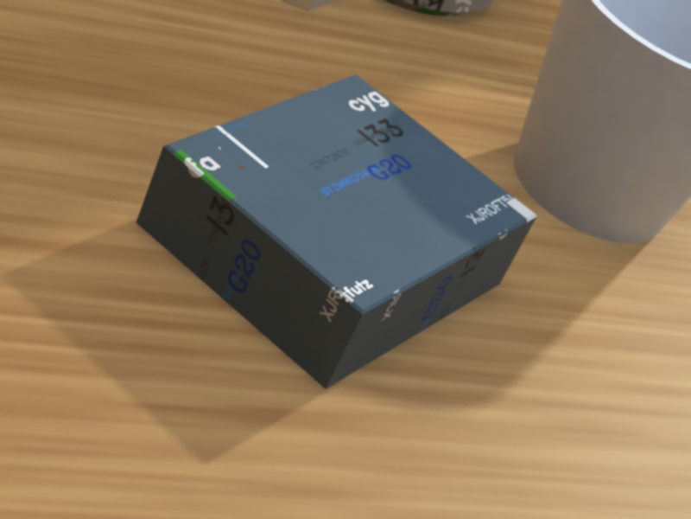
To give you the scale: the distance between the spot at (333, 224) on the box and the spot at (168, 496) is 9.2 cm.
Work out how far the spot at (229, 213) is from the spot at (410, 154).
7 cm
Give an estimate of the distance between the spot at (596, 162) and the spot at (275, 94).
10.5 cm
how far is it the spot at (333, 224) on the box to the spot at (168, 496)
9.2 cm
